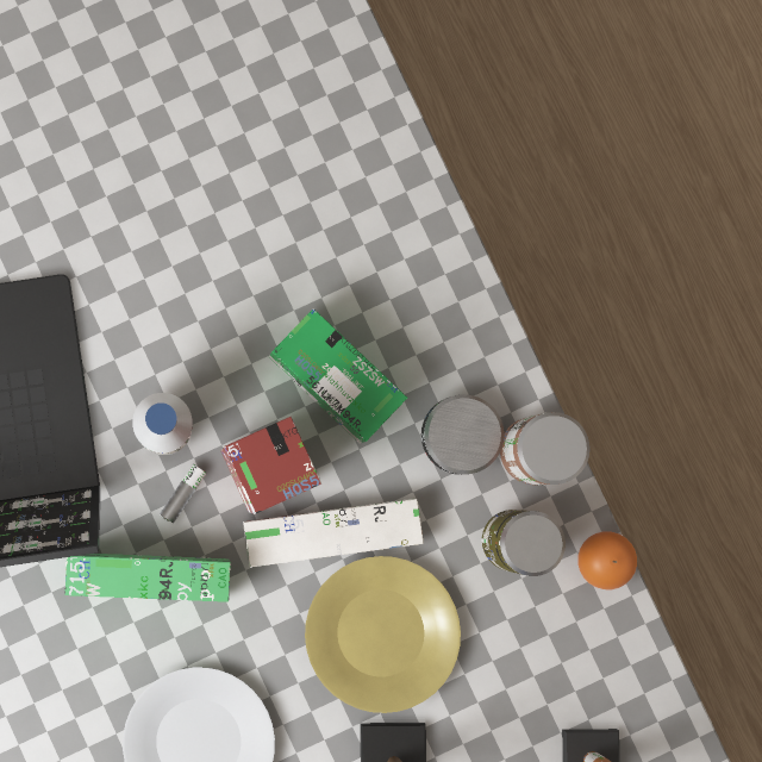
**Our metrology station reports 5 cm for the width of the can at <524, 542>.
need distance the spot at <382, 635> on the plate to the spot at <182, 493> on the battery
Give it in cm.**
Straight line: 21 cm.

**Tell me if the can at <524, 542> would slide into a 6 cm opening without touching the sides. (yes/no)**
yes

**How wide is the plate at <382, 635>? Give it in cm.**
13 cm wide.

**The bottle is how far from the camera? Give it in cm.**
133 cm.

